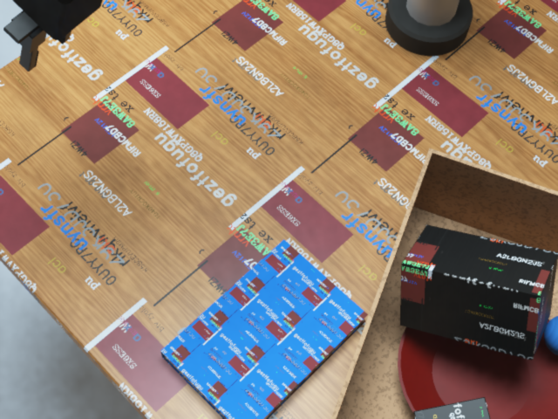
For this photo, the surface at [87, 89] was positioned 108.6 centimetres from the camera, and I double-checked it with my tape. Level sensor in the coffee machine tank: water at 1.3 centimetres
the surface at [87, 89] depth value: 108.6 centimetres
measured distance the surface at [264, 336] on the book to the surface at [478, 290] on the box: 22.6 centimetres
